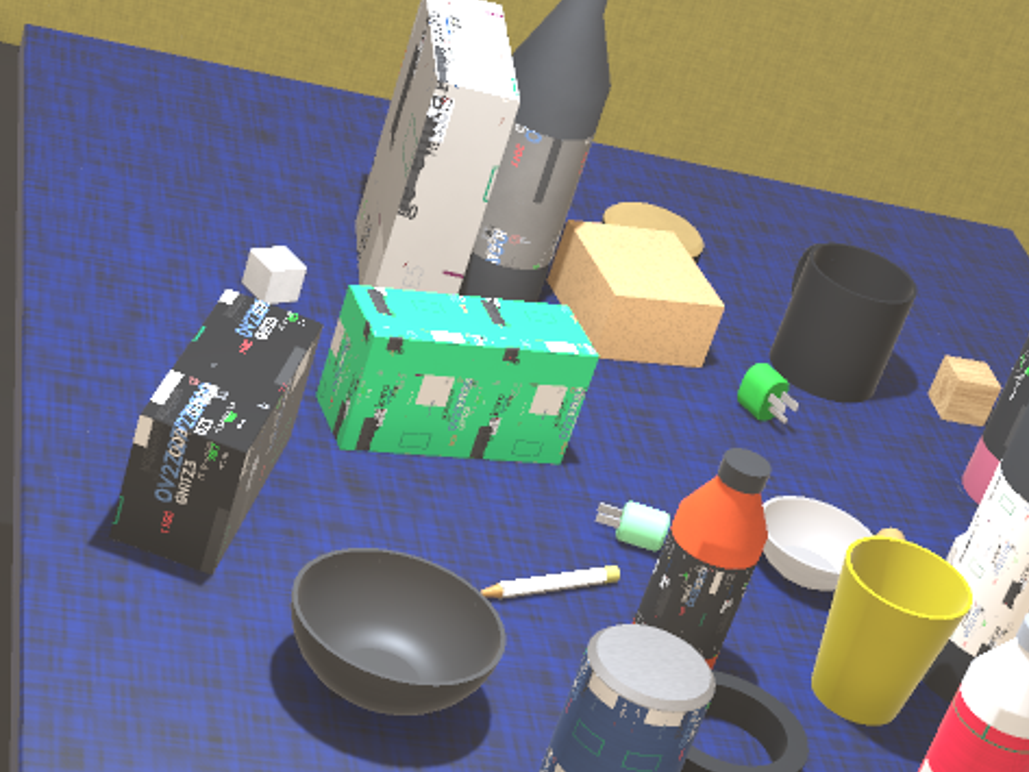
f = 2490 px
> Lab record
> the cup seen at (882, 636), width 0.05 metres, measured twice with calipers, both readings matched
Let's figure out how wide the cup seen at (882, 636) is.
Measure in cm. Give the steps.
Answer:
True span = 5.0 cm (given)
Answer: 5.0 cm
